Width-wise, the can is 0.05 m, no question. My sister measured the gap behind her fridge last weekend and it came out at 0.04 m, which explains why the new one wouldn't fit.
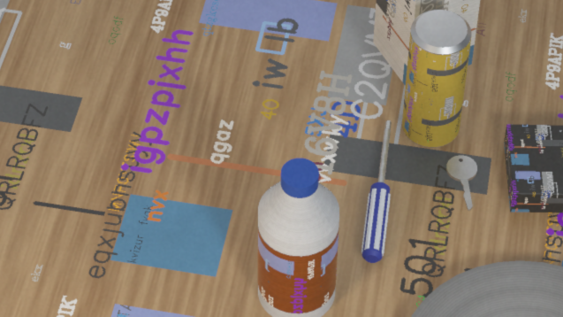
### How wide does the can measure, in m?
0.05 m

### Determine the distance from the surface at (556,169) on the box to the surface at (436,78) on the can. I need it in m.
It comes to 0.13 m.

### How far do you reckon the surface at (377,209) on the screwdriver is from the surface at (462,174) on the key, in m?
It comes to 0.09 m.

